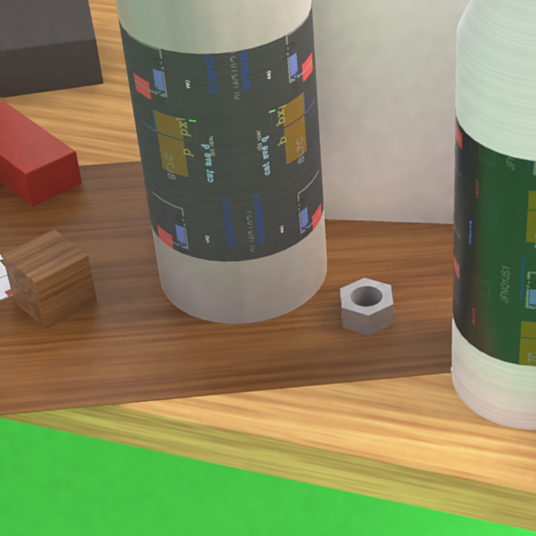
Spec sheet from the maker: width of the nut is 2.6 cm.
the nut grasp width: 2.6 cm
